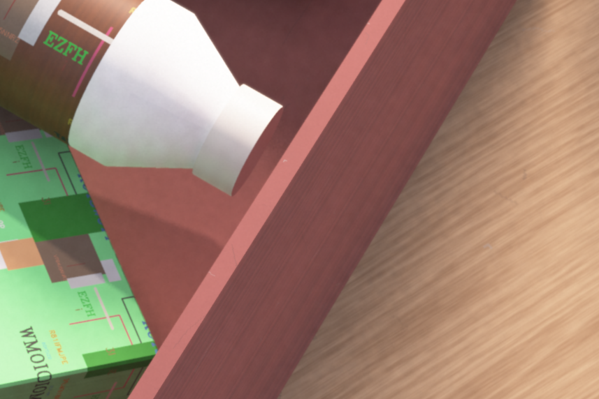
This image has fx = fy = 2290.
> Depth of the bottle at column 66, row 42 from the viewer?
~64.2 centimeters.
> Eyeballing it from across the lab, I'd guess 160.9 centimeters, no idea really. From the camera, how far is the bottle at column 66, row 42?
~64.2 centimeters.
